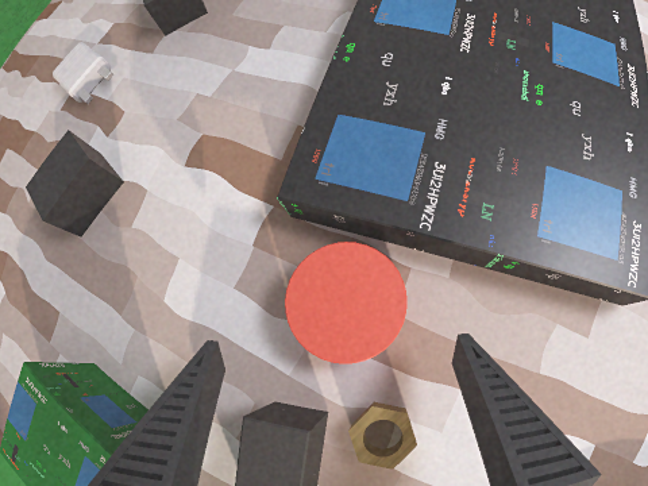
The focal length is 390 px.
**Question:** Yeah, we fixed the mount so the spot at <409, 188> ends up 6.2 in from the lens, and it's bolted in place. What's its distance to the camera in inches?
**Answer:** 6.2 in

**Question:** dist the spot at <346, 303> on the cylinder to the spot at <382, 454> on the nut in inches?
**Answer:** 2.7 in

